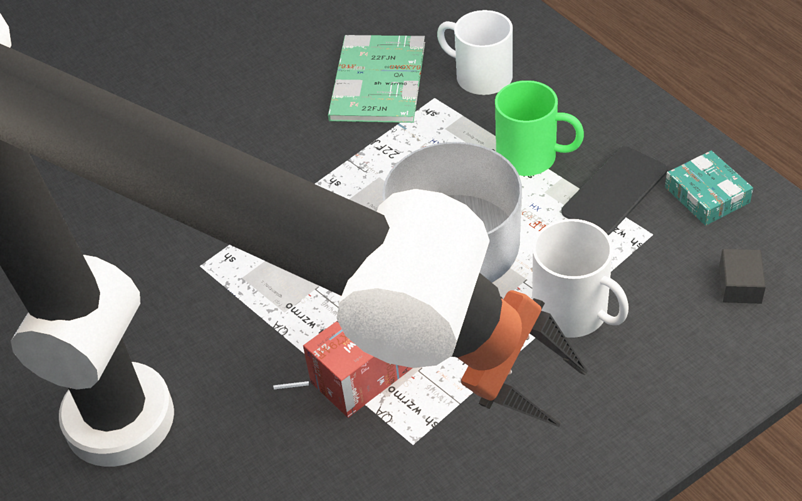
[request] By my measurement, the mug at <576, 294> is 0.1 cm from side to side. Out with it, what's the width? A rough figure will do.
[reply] About 0.1m, going by the photo. Is 0.1 cm a typo?
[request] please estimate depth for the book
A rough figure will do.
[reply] I'd say 1.8m.
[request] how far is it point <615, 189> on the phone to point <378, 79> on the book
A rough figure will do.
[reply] approx 0.4m
